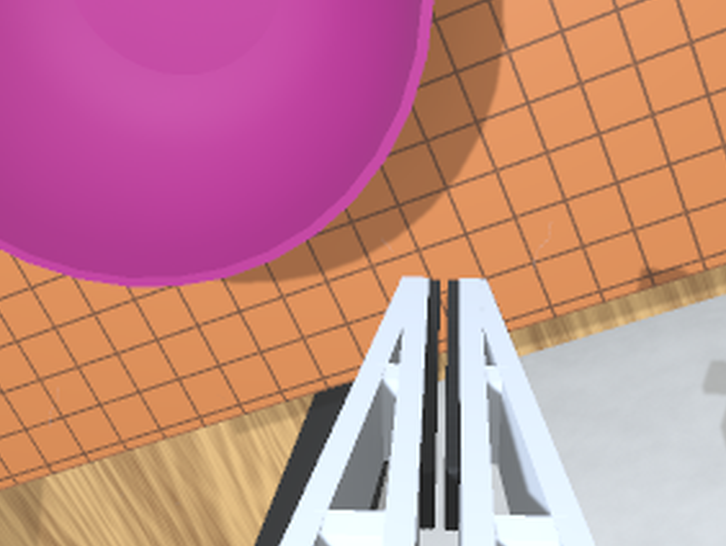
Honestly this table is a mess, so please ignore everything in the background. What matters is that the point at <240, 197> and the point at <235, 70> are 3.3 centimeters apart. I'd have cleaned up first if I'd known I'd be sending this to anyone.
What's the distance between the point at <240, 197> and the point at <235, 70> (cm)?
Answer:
3.3 centimeters
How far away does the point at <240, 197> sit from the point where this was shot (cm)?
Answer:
22 centimeters
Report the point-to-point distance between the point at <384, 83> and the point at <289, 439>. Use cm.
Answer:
71.1 centimeters
